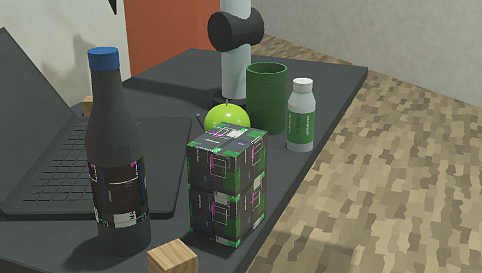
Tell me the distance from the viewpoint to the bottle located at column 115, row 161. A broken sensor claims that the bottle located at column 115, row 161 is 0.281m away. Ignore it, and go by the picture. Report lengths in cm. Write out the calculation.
True size ≈ 5.8 cm
Edges: (86, 155), (142, 147)
Size in pixels = √((142 - 86)² + (155 - 147)²) = 57 px
Focal length ≈ 490 px
Distance from the camera = focal length × true size / size in pixels = 490 × 5.8 / 57 = 49.9 cm
